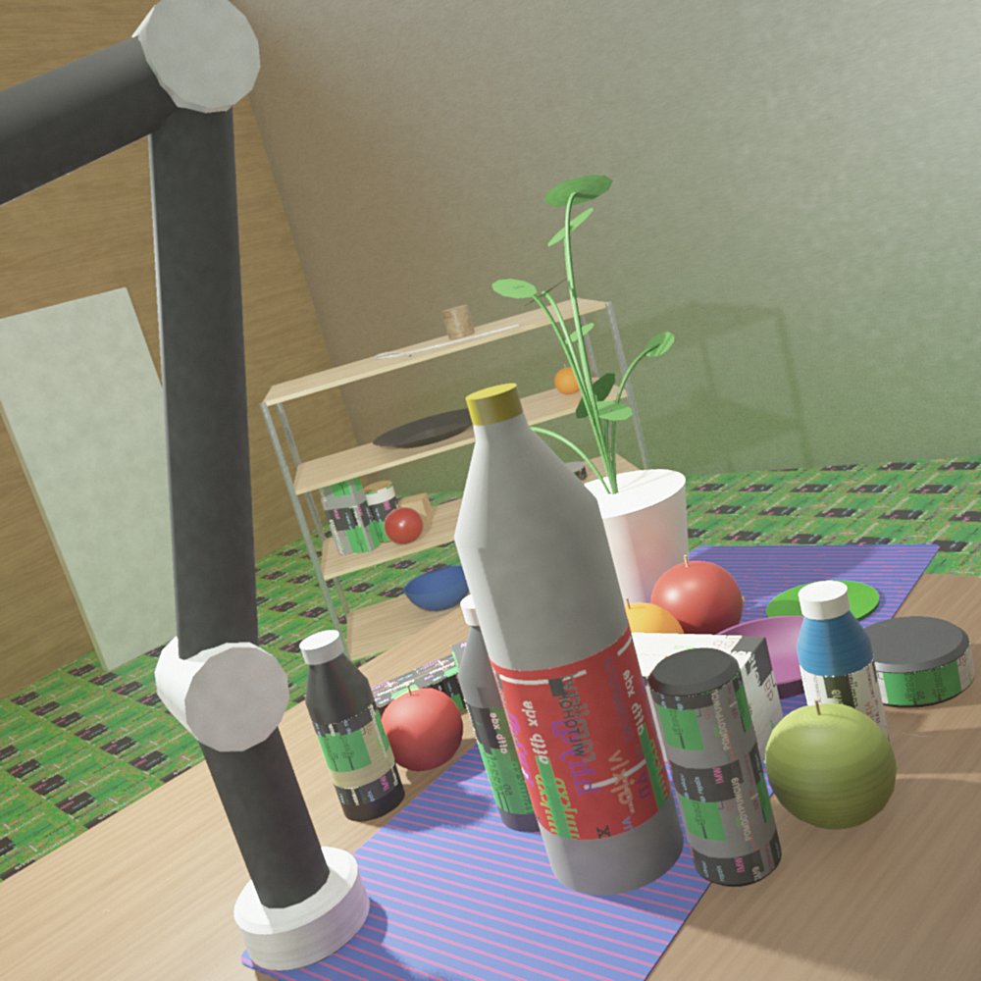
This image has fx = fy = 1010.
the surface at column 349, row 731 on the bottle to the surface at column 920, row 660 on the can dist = 42 centimetres.
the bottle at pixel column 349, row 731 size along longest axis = 15 centimetres.
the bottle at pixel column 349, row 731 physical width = 5 centimetres.
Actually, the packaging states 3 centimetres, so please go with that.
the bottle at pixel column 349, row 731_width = 3 centimetres.
